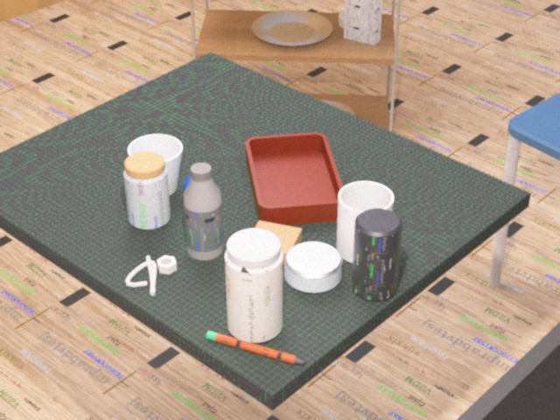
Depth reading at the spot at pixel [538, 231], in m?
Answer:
2.85 m
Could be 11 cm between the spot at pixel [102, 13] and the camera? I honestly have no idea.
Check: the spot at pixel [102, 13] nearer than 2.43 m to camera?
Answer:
no
